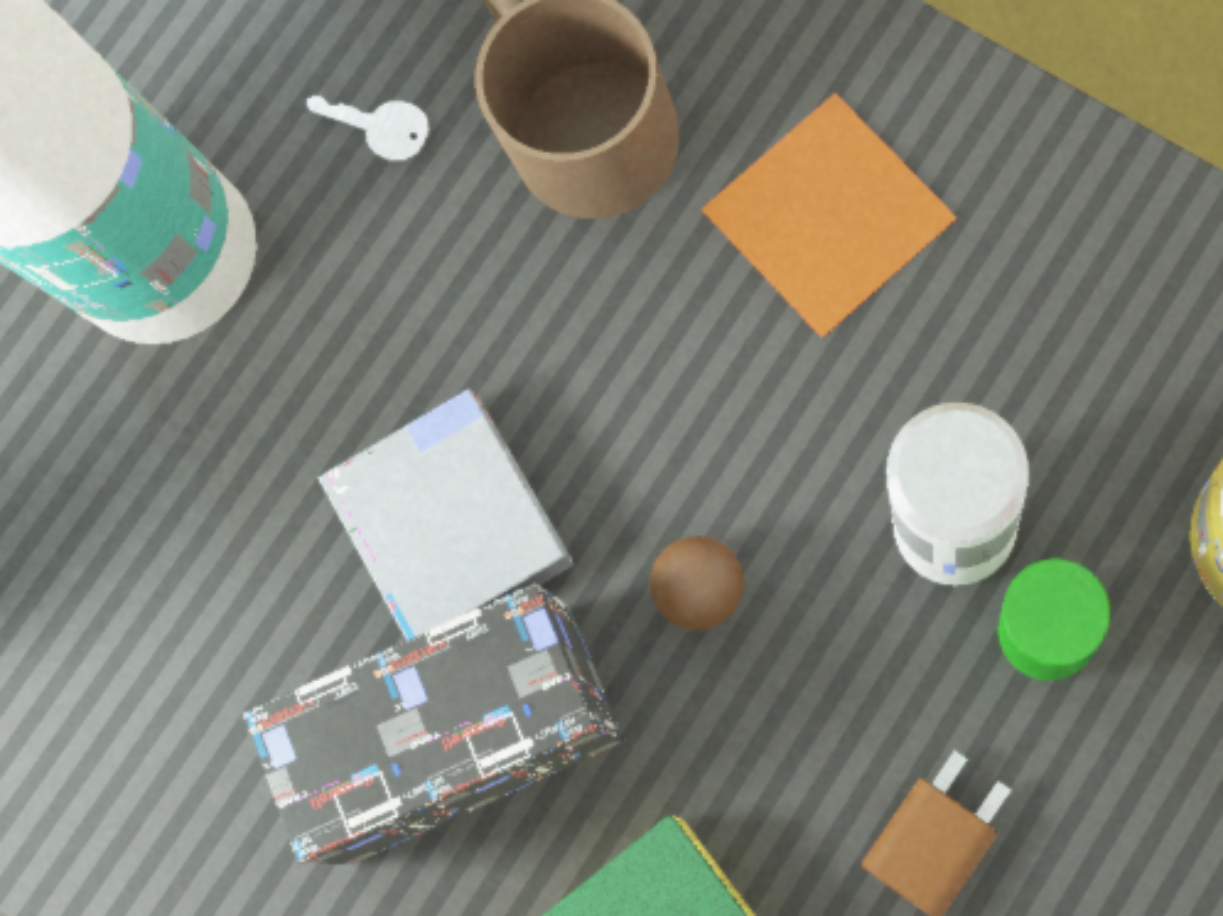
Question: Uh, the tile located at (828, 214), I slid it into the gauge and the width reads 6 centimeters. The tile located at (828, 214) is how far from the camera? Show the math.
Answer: Real size ≈ 6.0 cm (as stated)
Edge pixels: (762, 273), (894, 156)
Apparent size = √((894 - 762)² + (273 - 156)²) = 176 px
Focal length ≈ 2140 px
Distance = focal length · real size / apparent size = 2140 · 6.0 / 176 = 73.0 cm
